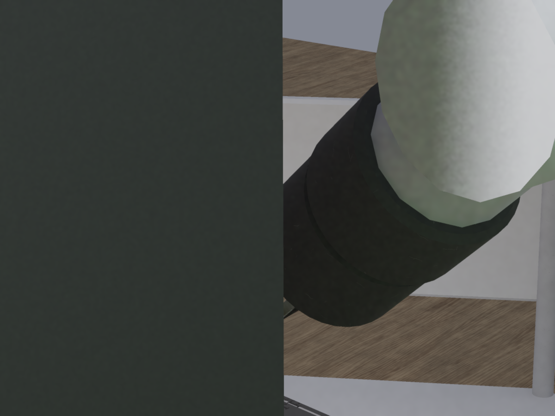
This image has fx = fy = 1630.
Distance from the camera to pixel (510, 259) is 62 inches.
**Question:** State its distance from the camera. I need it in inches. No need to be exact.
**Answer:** 62

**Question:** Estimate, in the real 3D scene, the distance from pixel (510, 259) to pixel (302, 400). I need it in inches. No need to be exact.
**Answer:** 10

